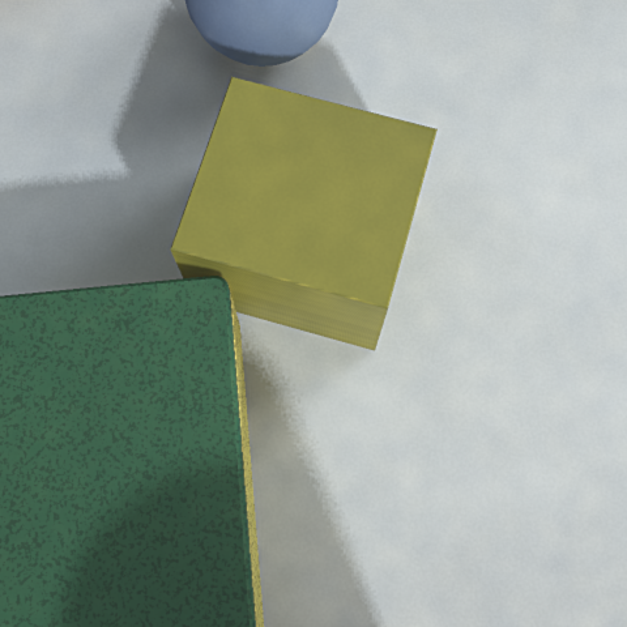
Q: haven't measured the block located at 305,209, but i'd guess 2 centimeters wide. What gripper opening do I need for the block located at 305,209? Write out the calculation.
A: Distance from the camera ≈ 19.5 cm
Edges: (194, 181), (406, 240)
Apparent size = √((406 − 194)² + (240 − 181)²) = 220 px
Focal length ≈ 850 px
Actual size = distance from the camera × apparent size ÷ focal length = 19.5 × 220 ÷ 850 = 5.0 cm
